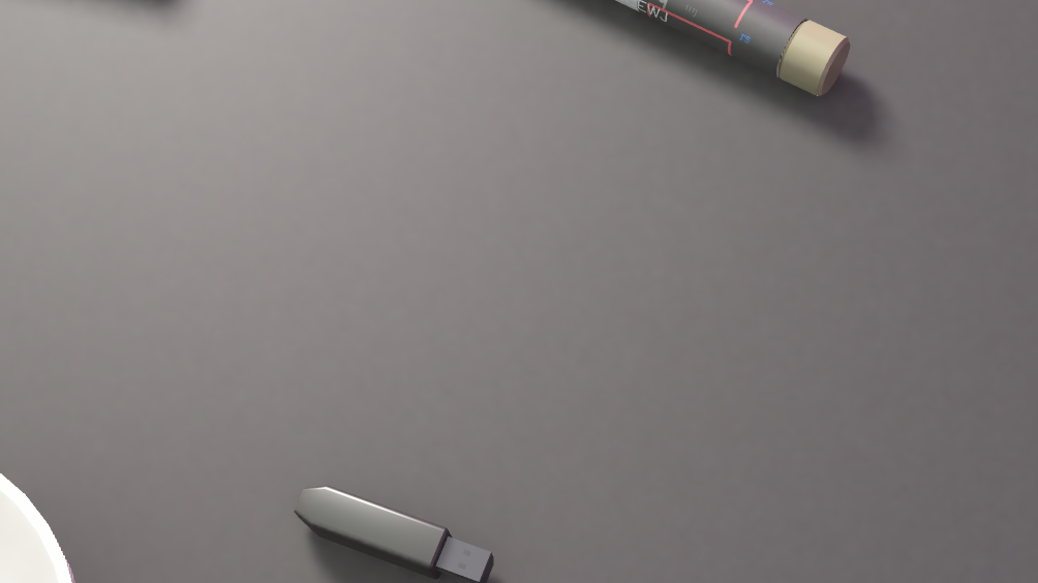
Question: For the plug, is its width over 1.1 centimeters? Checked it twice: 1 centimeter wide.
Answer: no

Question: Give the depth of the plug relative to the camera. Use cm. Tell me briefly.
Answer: It's 30.6 centimeters away.

